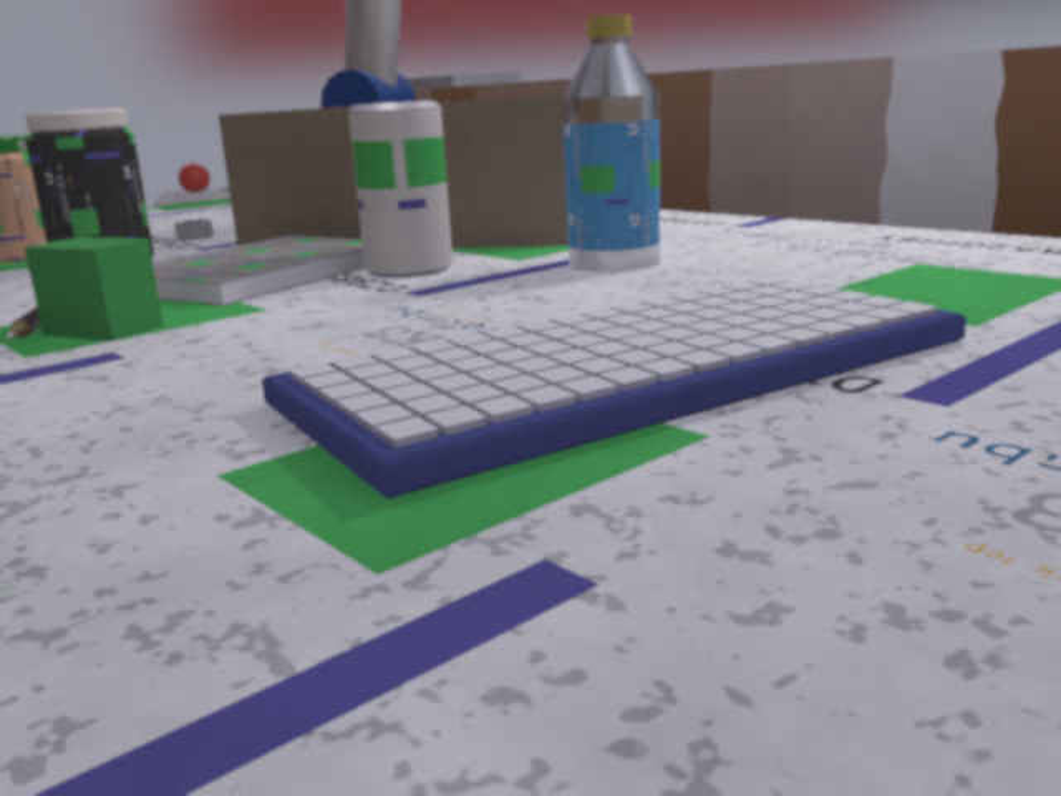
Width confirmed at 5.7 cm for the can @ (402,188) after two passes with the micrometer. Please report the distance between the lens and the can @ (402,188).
Approx. 59.6 cm.
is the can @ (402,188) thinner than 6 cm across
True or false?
True.
